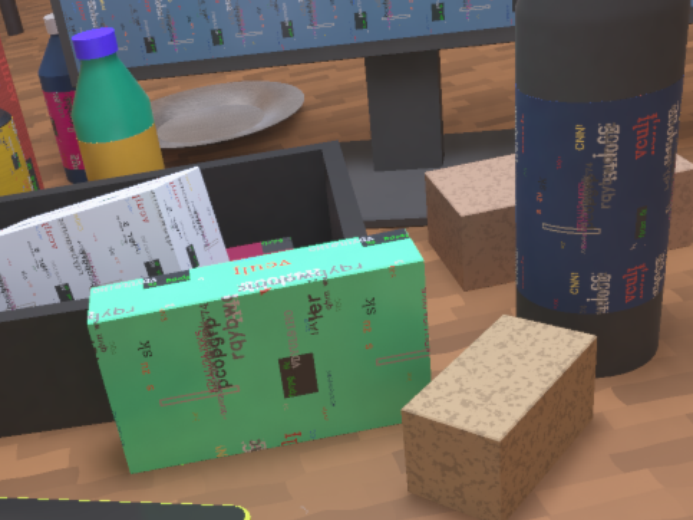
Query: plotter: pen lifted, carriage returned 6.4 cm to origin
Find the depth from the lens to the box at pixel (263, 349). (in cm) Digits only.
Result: 46.5
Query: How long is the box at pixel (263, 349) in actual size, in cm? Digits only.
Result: 16.3
